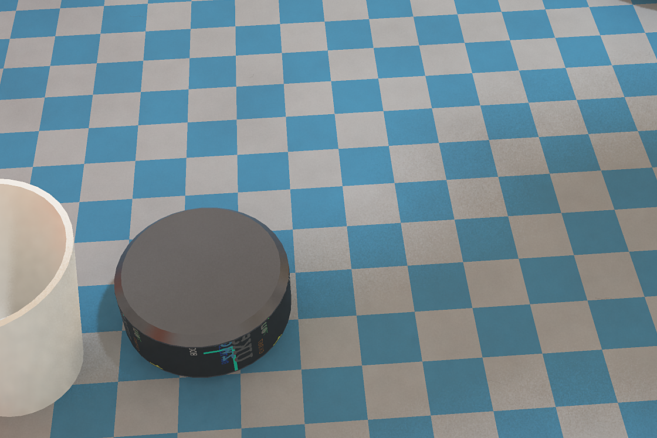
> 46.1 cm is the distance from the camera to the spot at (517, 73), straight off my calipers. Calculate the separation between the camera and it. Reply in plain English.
The camera is 46.1 cm from the spot at (517, 73).
